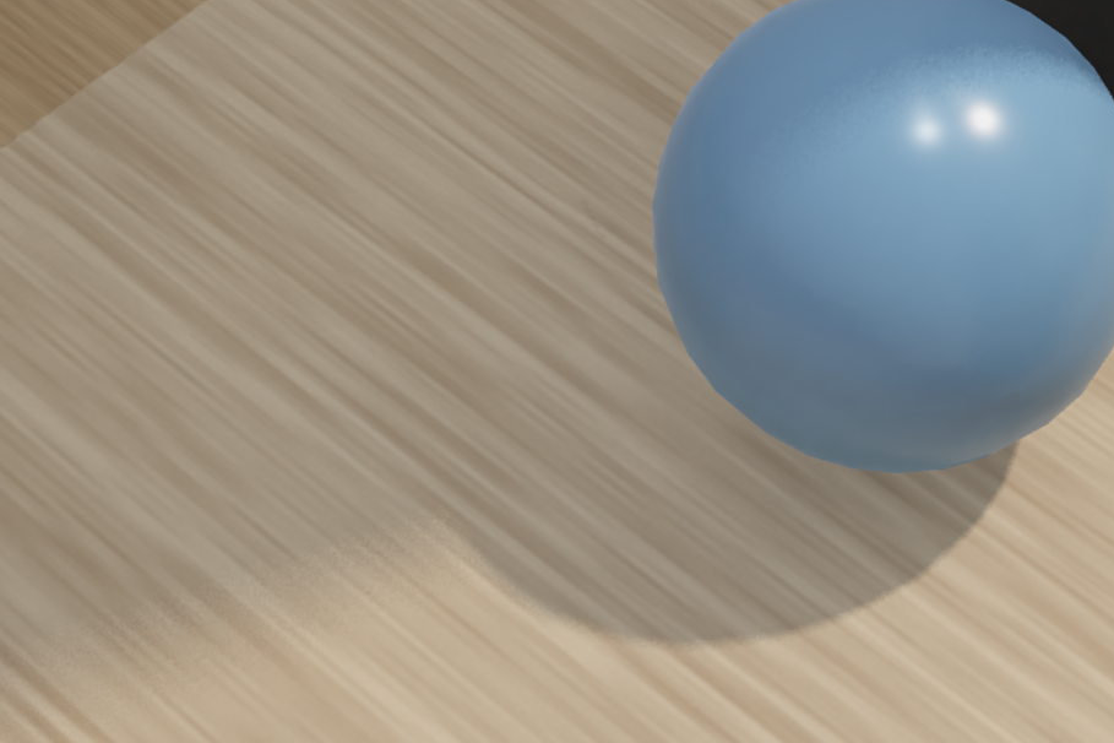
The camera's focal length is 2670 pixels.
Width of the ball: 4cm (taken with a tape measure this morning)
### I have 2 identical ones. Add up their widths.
8cm

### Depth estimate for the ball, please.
roughly 20.3cm

